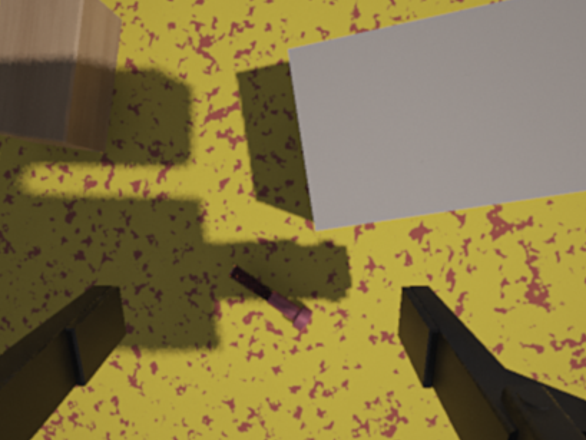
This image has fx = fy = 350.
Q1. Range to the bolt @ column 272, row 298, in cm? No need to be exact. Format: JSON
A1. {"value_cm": 13}

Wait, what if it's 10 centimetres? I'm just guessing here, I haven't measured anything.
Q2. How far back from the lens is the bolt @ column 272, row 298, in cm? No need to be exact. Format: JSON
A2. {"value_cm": 13}

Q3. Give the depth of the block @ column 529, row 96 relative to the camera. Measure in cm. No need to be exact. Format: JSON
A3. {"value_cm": 9}

